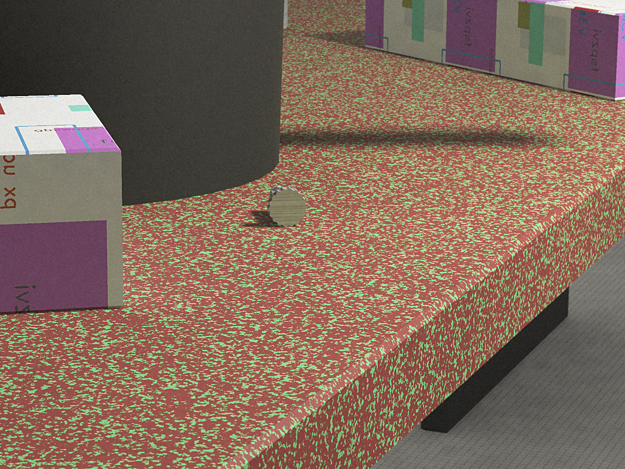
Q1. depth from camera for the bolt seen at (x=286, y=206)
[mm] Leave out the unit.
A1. 584

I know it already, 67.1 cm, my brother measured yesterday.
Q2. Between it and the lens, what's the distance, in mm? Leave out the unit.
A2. 671

